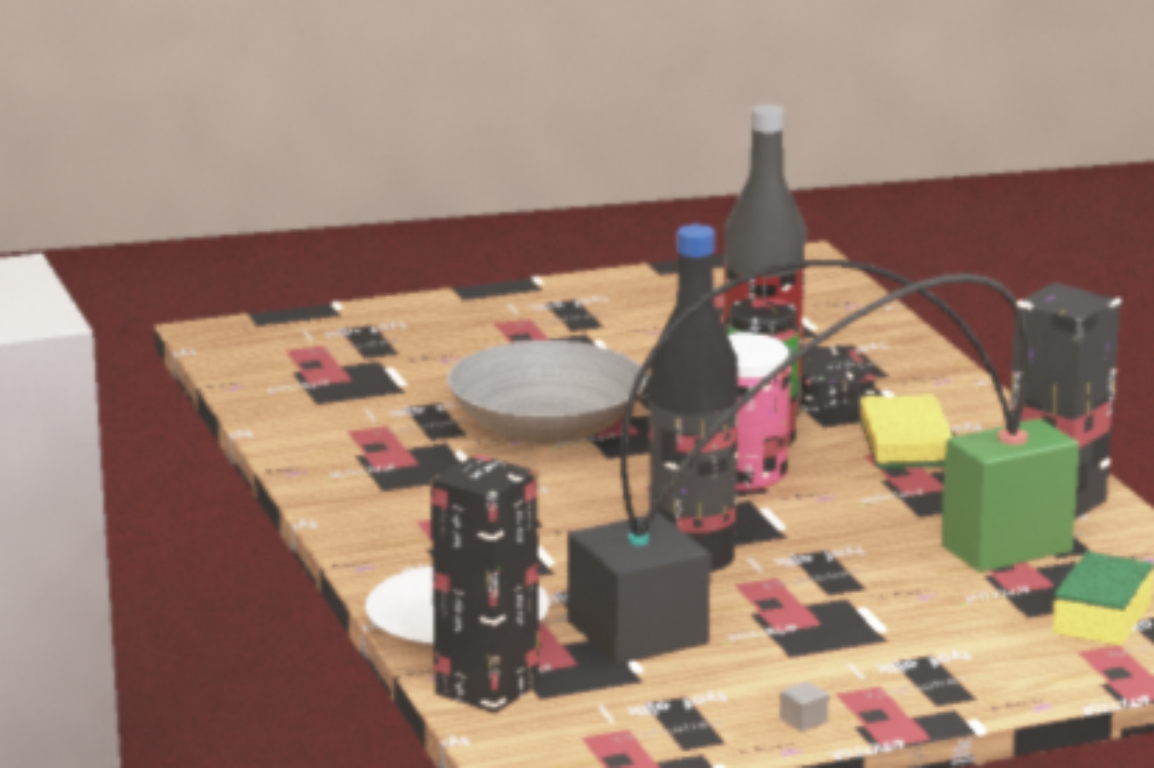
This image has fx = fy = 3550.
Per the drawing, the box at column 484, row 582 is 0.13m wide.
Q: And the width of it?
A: 0.13m
